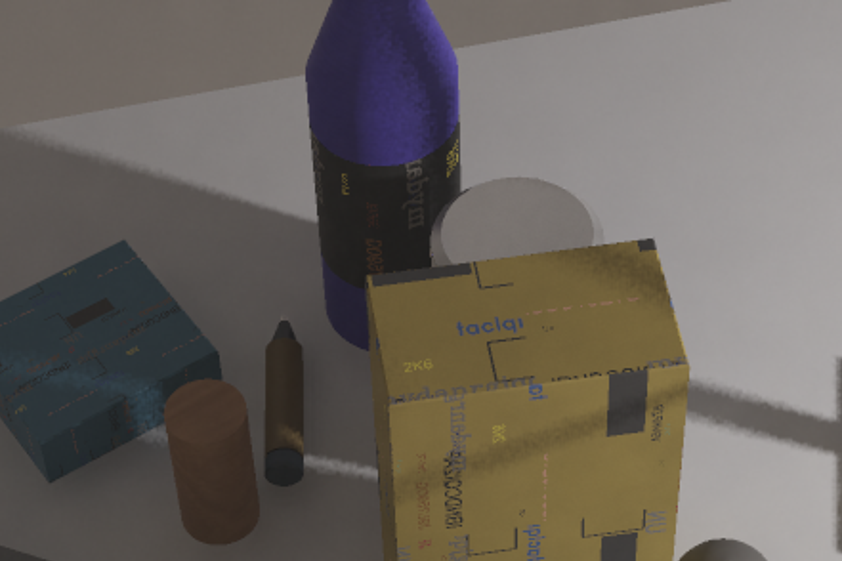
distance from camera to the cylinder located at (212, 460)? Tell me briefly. The depth is 986 millimeters.
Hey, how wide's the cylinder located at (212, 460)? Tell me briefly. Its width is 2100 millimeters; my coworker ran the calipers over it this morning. Roughly 31 millimeters. The 2100 millimeters figure must have the wrong number or unit.
